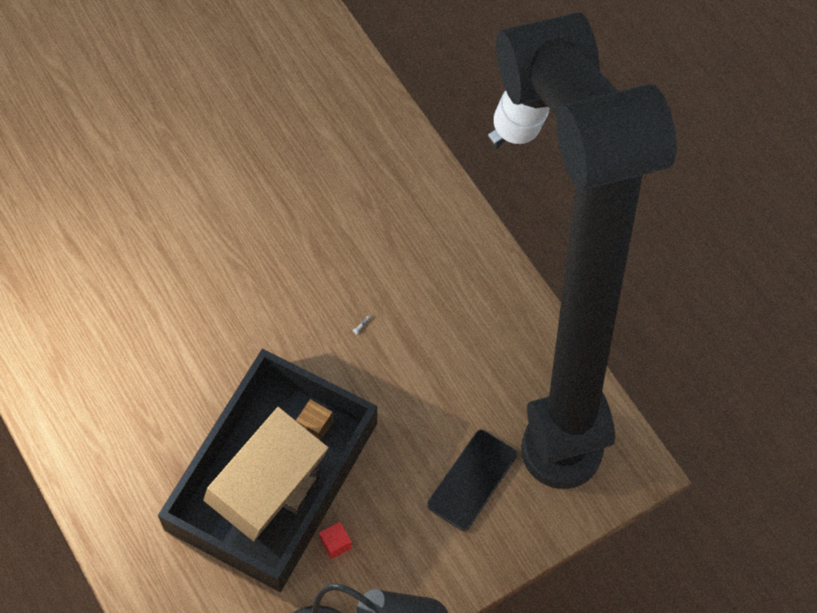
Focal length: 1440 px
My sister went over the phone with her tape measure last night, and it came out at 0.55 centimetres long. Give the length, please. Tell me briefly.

That 0.55 centimetres doesn't fit this picture. I'd estimate 15 centimetres.

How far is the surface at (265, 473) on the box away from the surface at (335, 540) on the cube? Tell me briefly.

About 15 centimetres, straight-line.

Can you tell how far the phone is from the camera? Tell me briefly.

Maybe 219 centimetres.

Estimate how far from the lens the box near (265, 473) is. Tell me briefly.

206 centimetres or so.

